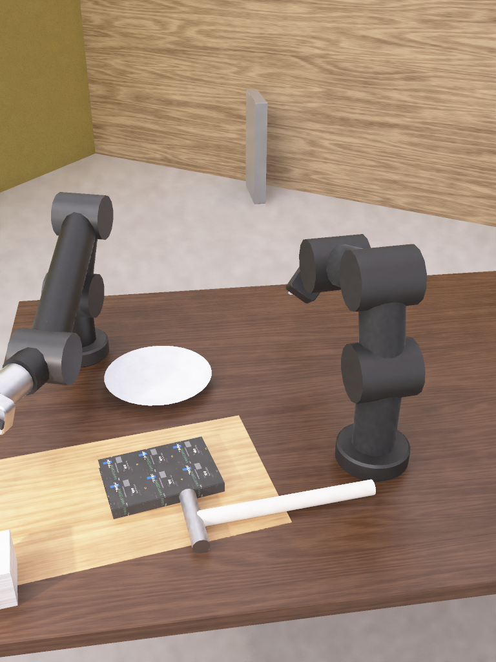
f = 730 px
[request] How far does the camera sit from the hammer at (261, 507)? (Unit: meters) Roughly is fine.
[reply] 1.11m
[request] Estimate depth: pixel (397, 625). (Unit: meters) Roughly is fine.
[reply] 1.78m
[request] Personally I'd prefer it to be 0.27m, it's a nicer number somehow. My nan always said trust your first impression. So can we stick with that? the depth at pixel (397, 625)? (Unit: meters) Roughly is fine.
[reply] 1.78m
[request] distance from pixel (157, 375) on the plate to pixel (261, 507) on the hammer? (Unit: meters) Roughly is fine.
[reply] 0.44m
